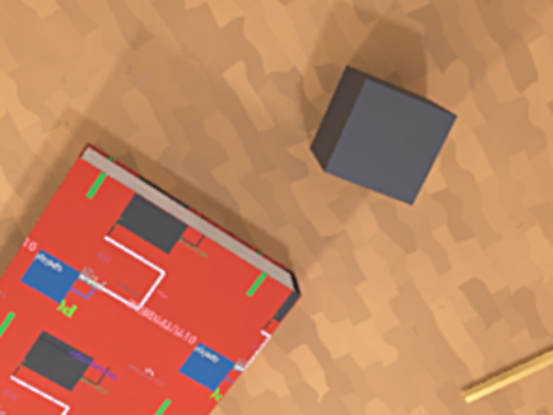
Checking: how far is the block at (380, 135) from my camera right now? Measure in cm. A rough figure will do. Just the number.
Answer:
36
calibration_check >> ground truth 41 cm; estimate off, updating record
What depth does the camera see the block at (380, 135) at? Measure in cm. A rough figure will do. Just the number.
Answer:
41
